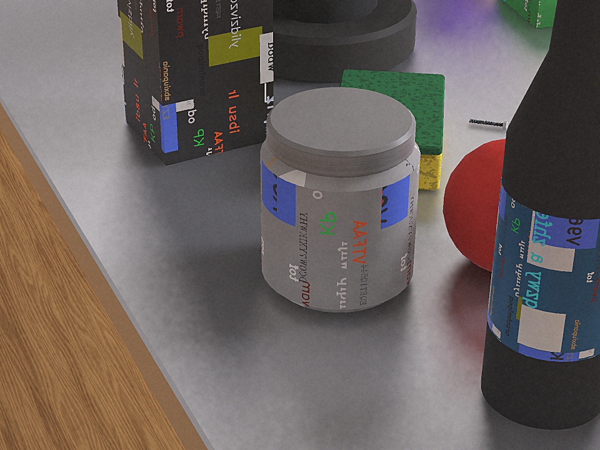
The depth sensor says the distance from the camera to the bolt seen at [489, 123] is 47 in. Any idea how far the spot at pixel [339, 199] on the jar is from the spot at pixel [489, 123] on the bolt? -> 14.1 in
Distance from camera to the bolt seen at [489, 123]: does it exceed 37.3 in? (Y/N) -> Y
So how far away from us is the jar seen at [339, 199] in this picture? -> 34.6 in
